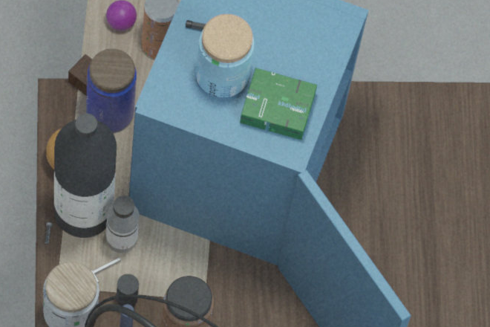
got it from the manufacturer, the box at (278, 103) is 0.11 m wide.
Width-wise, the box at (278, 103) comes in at 0.11 m.
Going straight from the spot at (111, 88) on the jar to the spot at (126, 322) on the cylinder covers 0.43 m.
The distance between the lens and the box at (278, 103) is 4.54 m.
